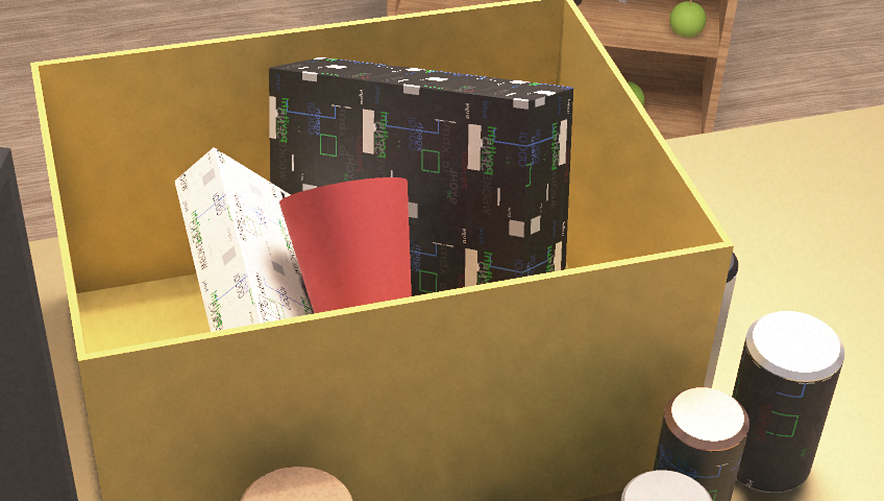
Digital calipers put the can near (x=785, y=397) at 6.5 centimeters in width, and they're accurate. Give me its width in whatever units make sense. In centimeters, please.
6.5
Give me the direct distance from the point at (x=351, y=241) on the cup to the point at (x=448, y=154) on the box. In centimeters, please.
10.8
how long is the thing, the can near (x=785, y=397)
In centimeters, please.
13.3
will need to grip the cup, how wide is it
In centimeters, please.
7.2
